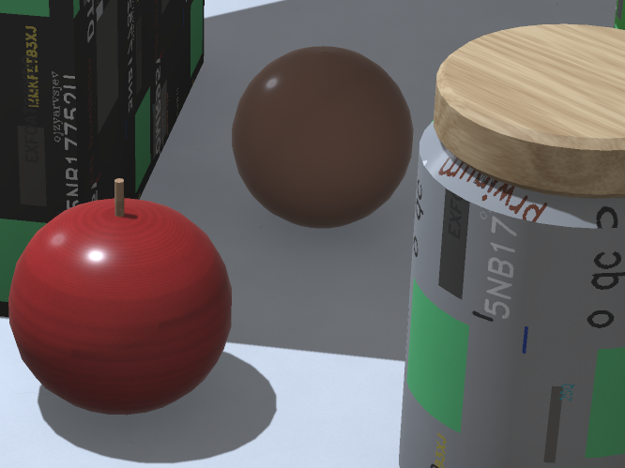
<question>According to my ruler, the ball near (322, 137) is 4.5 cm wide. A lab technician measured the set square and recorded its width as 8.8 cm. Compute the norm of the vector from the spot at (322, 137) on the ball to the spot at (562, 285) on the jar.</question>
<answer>13.8 cm</answer>
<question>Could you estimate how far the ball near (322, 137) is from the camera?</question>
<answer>53.2 cm</answer>
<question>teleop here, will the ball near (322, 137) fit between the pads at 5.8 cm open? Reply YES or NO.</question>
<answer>YES</answer>
